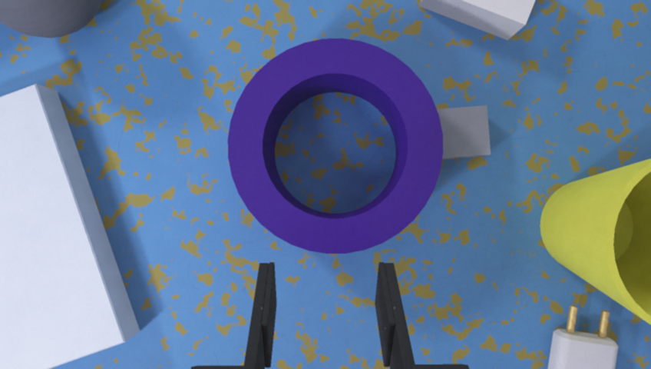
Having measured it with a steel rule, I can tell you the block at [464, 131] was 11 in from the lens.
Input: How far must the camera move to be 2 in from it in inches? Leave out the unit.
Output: 9
